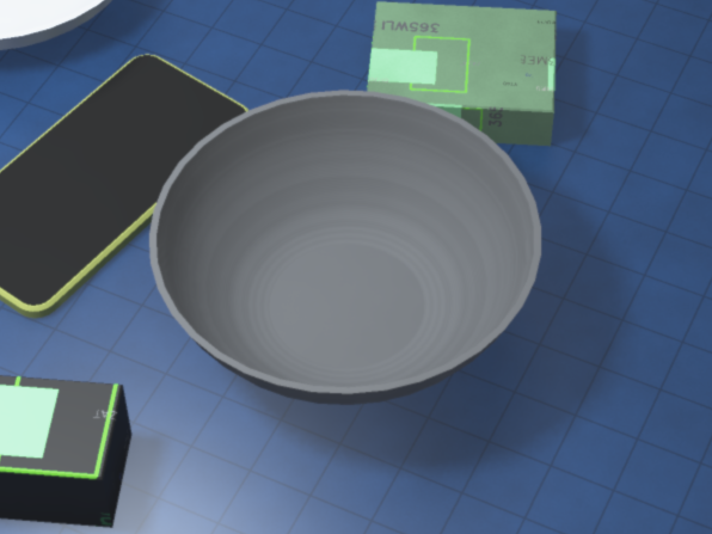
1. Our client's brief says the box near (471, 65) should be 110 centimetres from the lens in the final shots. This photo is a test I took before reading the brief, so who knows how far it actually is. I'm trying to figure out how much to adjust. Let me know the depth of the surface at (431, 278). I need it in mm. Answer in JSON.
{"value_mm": 847}
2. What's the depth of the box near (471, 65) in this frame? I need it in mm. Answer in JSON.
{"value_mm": 903}
